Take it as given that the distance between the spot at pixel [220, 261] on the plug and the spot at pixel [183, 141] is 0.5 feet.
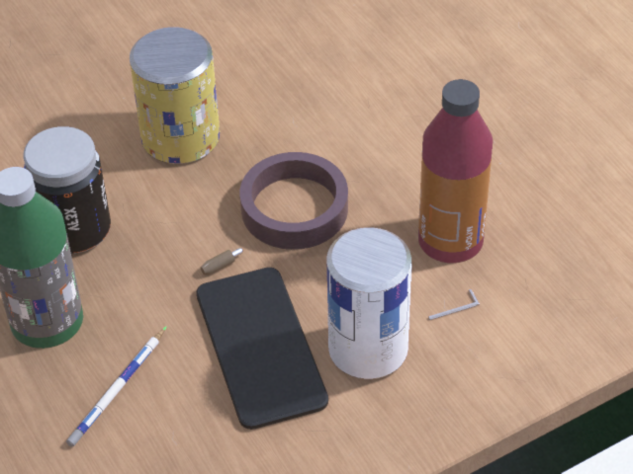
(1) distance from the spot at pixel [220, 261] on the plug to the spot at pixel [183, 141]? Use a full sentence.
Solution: From the spot at pixel [220, 261] on the plug to the spot at pixel [183, 141] it is 0.5 feet.
